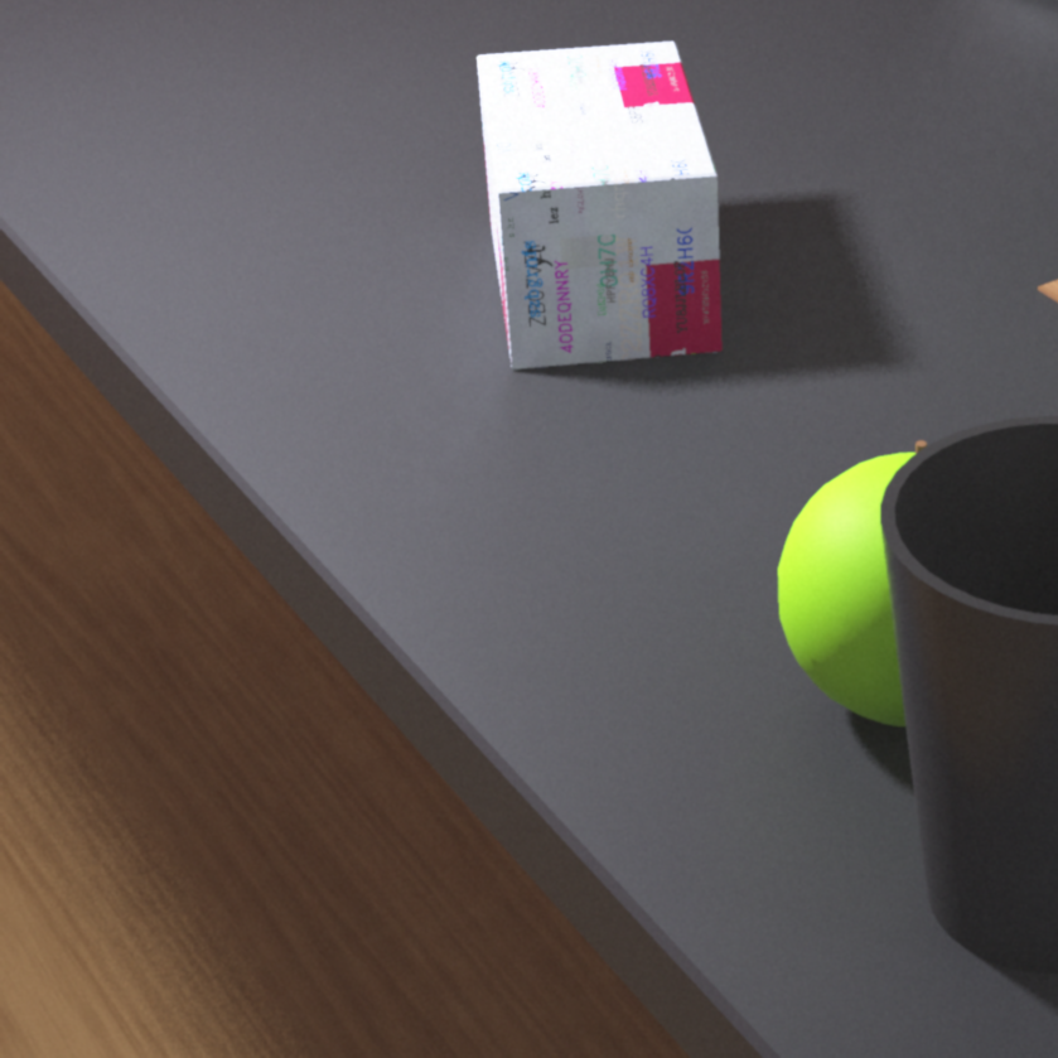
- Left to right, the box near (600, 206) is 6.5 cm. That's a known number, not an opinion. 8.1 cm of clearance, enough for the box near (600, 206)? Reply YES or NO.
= YES
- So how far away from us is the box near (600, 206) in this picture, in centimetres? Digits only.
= 74.6
